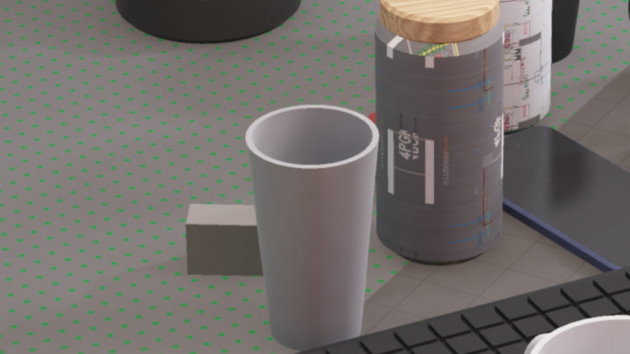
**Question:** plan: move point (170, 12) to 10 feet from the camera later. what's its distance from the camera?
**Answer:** approximately 7 feet

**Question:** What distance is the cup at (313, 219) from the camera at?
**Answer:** approximately 6 feet

